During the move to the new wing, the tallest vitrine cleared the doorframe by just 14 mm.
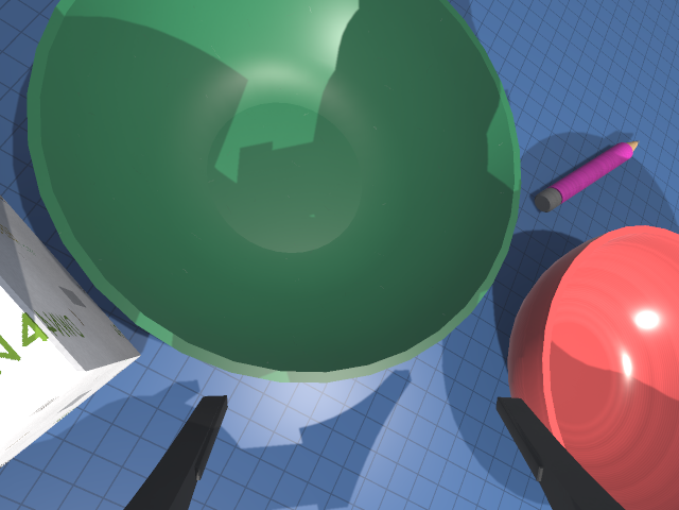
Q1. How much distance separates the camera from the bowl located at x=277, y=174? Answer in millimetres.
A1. 181 mm.

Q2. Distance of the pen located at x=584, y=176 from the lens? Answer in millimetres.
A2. 227 mm.

